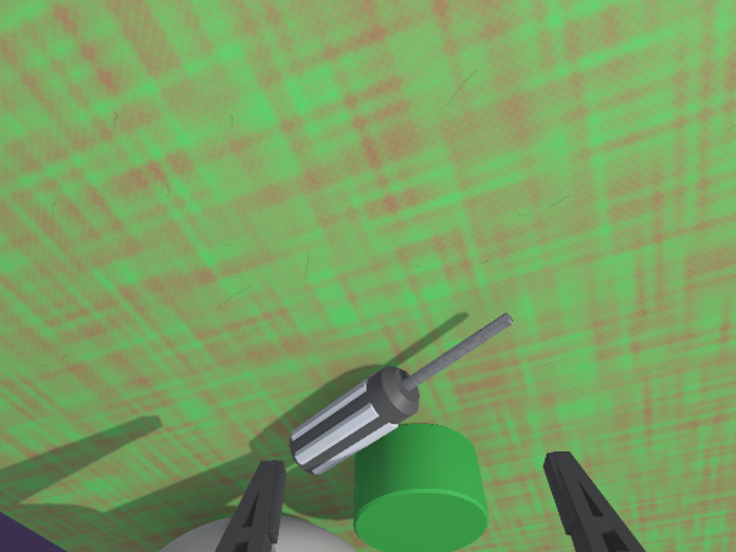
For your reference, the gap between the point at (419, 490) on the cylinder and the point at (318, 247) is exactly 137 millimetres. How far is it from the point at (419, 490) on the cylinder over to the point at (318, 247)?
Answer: I'll go with the given 137 millimetres.
